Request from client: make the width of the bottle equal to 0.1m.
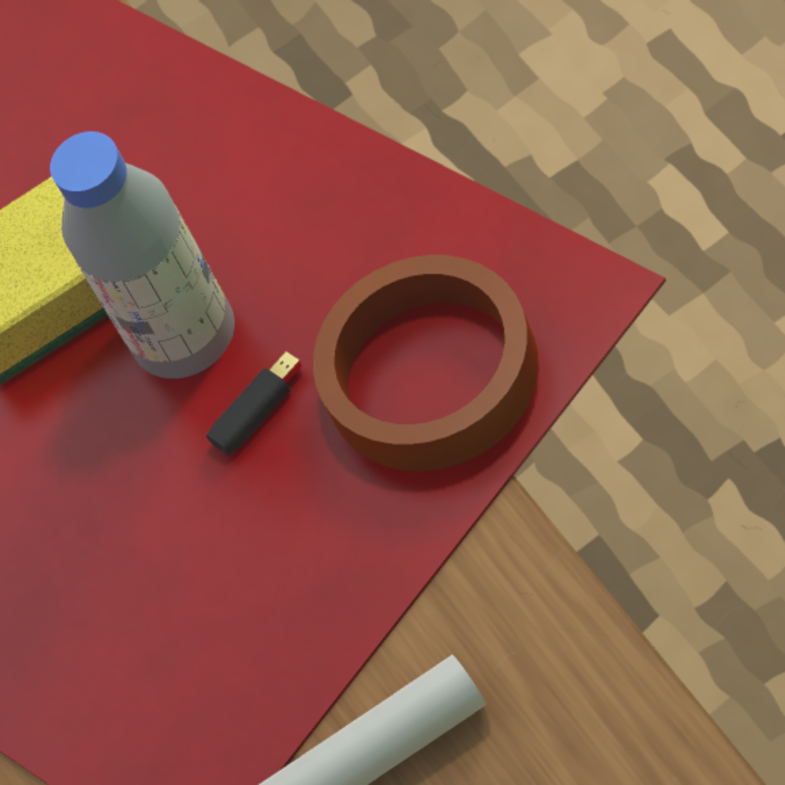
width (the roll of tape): 0.09m.
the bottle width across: 0.05m.
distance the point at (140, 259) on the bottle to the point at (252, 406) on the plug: 0.09m.
